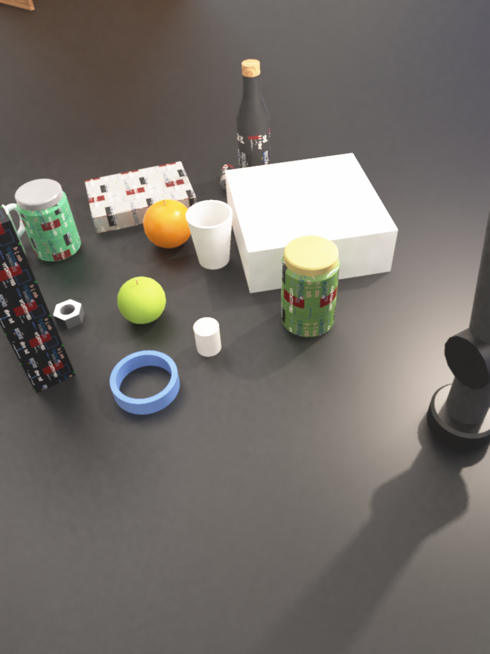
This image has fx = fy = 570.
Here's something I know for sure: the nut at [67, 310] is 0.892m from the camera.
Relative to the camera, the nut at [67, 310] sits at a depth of 0.892m.
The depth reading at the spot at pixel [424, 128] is 1.238m.
